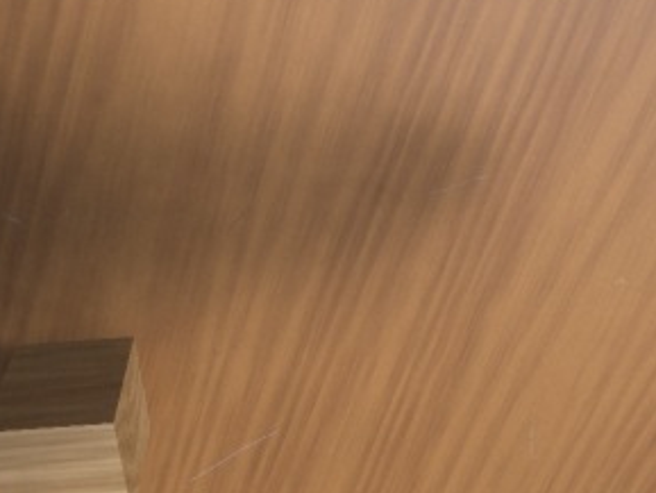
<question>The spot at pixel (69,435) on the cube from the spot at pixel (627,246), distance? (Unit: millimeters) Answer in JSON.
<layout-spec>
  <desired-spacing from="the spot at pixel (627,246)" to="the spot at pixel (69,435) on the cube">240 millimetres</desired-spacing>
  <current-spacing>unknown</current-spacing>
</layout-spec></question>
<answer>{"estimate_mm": 113}</answer>
